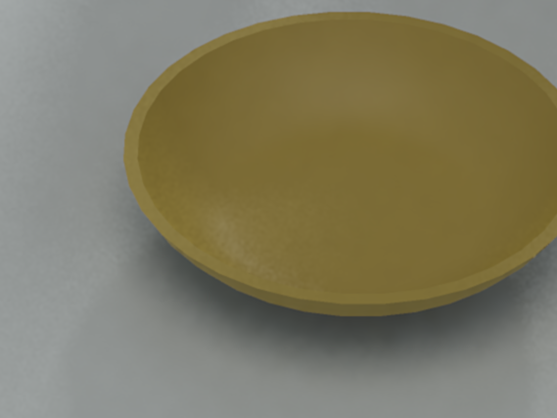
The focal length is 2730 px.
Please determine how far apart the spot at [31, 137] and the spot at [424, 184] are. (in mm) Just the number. 89
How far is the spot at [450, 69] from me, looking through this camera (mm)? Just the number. 606
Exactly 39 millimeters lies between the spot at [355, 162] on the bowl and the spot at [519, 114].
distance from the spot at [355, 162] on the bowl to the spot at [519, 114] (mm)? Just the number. 39
